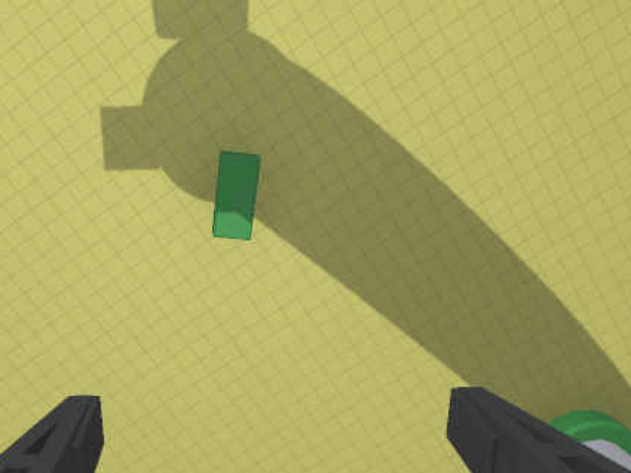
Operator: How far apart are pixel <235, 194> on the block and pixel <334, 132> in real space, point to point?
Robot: 88 millimeters.
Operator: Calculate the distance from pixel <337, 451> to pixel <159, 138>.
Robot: 299 millimeters.
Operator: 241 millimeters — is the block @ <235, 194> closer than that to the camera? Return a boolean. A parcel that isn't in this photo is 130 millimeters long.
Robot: False
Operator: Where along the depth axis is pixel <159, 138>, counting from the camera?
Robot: 389 millimeters.
